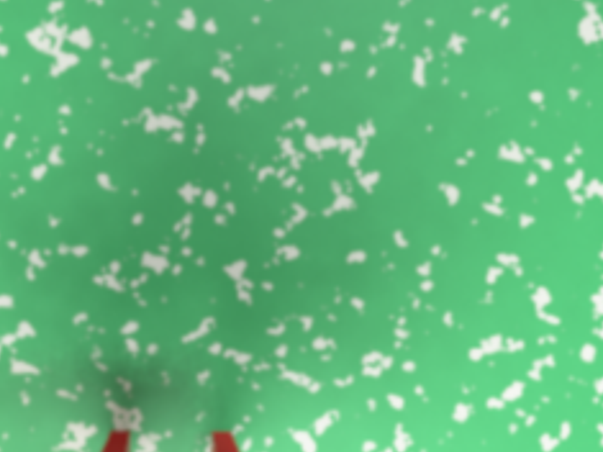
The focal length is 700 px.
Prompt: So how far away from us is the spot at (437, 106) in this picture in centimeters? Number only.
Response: 14.2

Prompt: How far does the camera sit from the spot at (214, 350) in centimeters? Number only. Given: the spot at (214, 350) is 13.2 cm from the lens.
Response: 13.2

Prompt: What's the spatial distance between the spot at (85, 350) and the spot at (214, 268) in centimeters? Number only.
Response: 2.9

